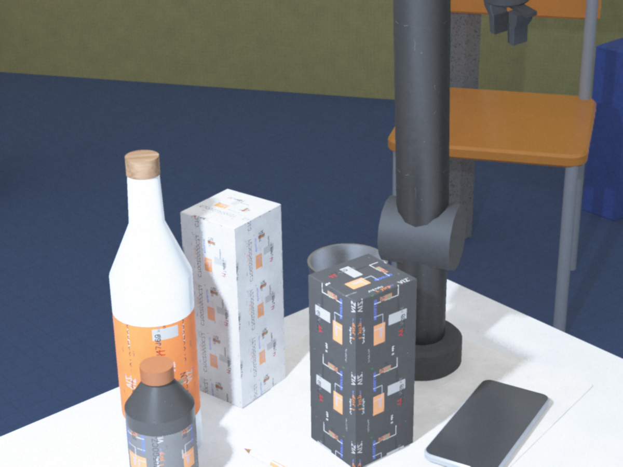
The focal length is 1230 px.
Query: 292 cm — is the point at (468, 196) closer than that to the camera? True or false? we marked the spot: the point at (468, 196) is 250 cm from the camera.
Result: True
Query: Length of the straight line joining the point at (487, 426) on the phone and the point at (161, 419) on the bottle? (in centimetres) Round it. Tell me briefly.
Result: Straight line: 26 cm.
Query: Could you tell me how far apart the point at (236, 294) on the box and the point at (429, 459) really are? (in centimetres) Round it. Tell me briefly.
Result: I get 19 cm.
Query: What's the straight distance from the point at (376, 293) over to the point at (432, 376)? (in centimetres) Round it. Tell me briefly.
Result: I get 18 cm.
